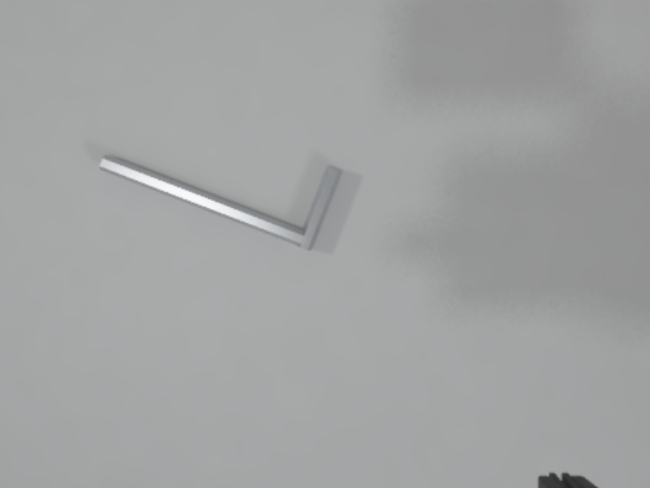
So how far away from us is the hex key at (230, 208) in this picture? roughly 21.7 cm
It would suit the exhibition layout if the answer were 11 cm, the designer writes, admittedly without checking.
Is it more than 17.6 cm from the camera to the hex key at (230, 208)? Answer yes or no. yes
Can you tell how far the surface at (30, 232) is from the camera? roughly 22 cm
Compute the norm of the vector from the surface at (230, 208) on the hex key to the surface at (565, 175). roughly 11.7 cm
